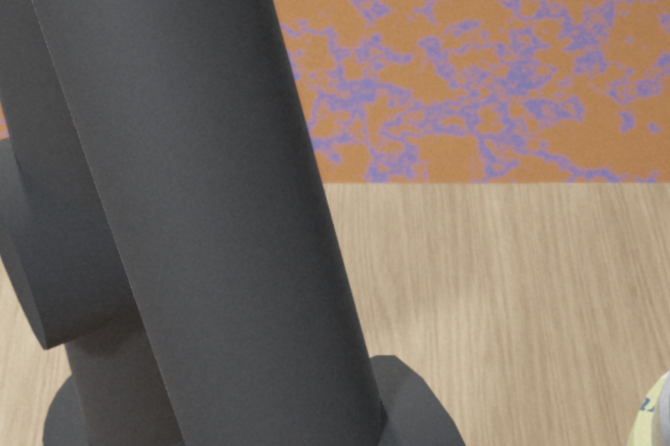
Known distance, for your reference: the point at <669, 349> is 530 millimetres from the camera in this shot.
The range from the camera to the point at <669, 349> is 530 millimetres.
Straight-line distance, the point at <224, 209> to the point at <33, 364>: 297 millimetres.
